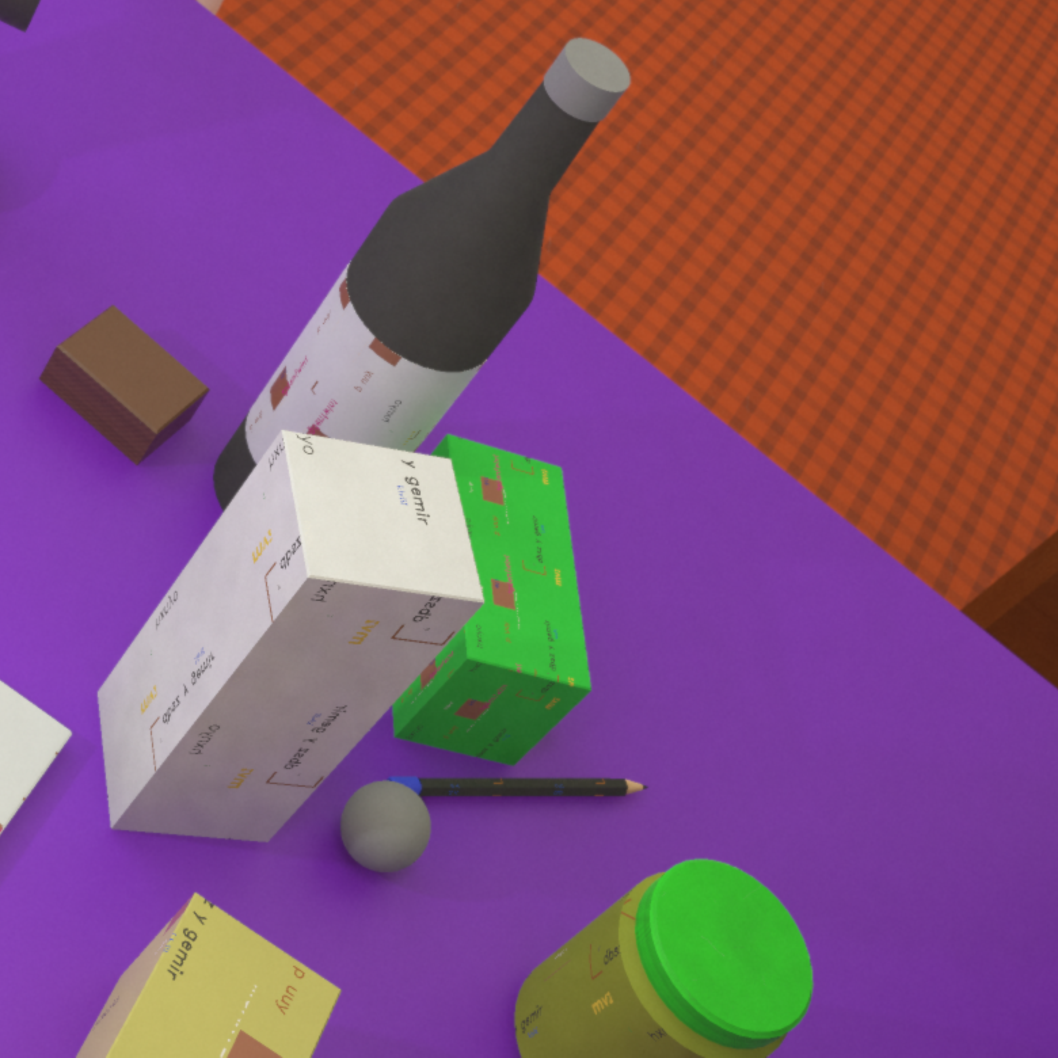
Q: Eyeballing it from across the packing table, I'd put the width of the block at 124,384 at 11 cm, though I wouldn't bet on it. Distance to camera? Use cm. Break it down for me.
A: Physical size ~ 6.9 cm
Edges: (70, 336), (177, 430)
Size in pixels = sqrt((177 - 70)**2 + (430 - 336)**2) = 142 px
Focal length ~ 2050 px
Distance from the camera = focal length * physical size / size in pixels = 2050 * 6.9 / 142 = 99.6 cm
